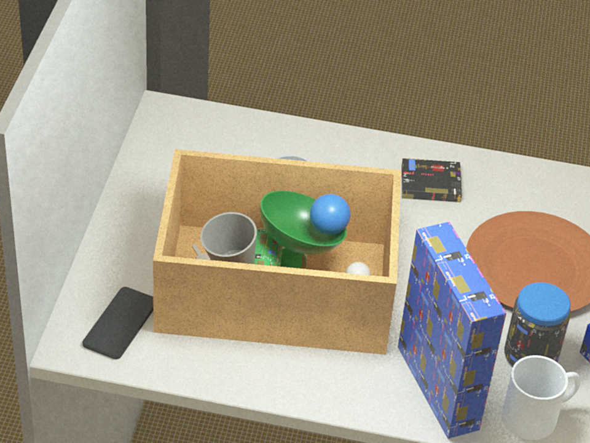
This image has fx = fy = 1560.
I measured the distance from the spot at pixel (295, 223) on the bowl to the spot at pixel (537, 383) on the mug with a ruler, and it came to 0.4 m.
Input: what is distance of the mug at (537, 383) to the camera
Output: Approx. 2.06 m
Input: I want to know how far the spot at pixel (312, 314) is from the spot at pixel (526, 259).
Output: Approx. 0.37 m
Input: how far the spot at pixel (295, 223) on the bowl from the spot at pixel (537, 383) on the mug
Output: 0.4 m
